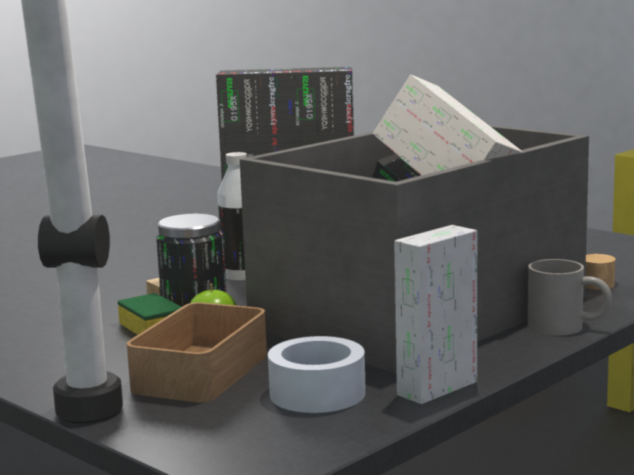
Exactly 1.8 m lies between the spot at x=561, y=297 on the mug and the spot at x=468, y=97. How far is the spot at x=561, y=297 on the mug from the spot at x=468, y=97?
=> 1.8 m
